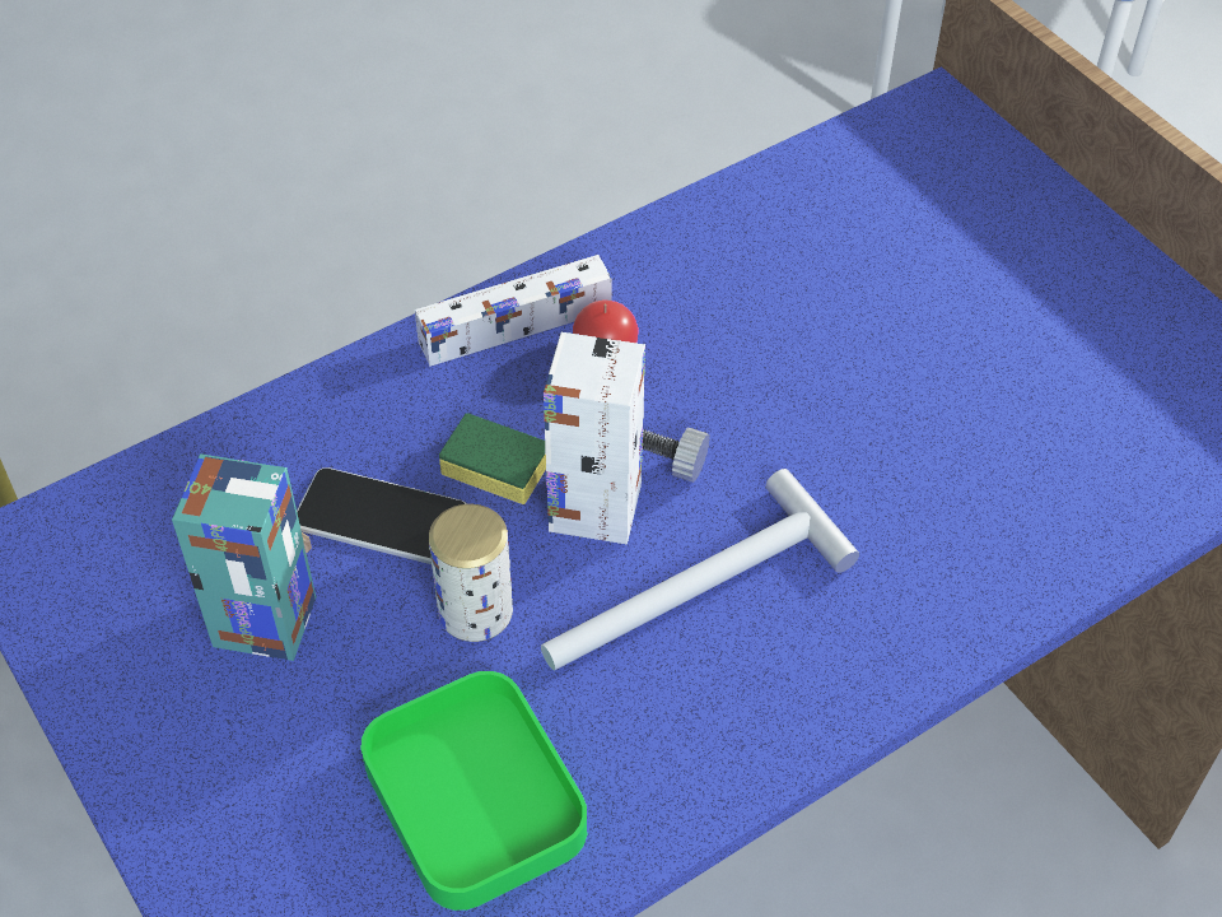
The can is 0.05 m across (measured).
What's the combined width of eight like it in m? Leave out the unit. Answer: 0.4
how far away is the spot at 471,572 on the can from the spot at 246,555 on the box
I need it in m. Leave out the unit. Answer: 0.15
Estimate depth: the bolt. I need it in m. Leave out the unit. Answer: 1.3
